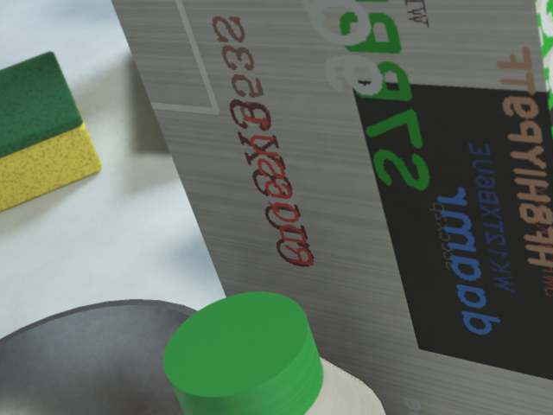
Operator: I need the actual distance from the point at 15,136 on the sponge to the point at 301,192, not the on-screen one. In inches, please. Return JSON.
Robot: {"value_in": 11.1}
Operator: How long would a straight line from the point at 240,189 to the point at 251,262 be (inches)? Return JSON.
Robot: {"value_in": 1}
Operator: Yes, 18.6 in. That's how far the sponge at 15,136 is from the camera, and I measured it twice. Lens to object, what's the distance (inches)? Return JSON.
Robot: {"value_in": 18.6}
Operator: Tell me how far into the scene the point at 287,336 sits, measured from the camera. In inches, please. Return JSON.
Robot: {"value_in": 7.5}
